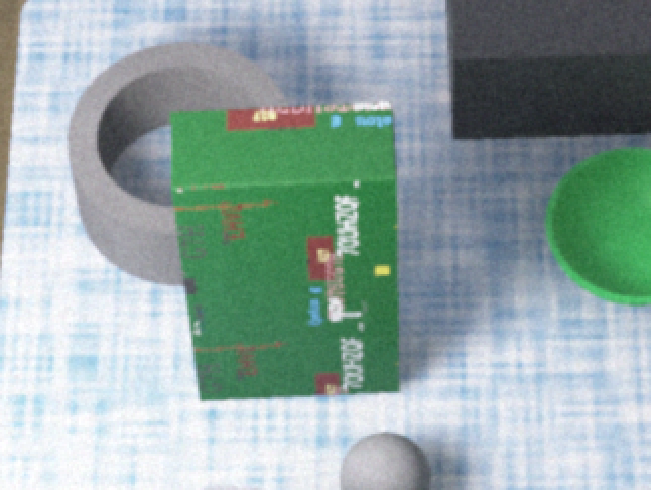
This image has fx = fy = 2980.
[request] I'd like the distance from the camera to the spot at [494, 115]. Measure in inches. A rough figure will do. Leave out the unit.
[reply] 54
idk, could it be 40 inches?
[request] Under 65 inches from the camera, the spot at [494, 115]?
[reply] yes
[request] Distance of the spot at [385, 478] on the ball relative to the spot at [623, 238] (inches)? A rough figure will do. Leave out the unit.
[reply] 7
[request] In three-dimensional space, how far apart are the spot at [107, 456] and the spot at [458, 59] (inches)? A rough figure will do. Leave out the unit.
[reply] 9
